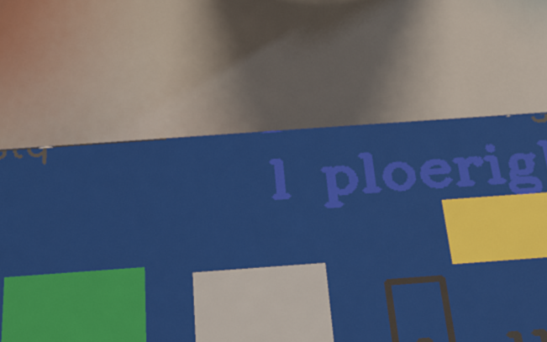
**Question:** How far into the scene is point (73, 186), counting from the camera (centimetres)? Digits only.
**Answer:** 18.9

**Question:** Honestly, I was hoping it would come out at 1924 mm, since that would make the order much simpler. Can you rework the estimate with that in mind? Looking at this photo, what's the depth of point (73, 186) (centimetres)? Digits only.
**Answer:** 18.9

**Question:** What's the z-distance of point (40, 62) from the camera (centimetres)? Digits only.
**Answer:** 24.6

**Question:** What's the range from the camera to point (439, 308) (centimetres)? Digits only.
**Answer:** 17.9

